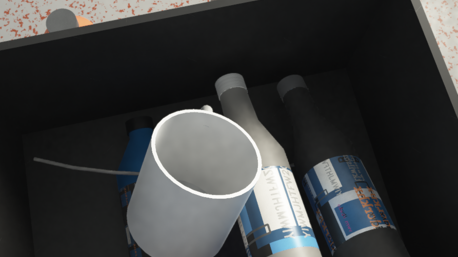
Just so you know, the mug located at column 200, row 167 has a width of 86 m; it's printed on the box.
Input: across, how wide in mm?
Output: Roughly 86 mm. The 86 m figure must have the wrong number or unit.
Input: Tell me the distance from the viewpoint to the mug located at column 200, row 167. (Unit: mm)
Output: Close to 558 mm.
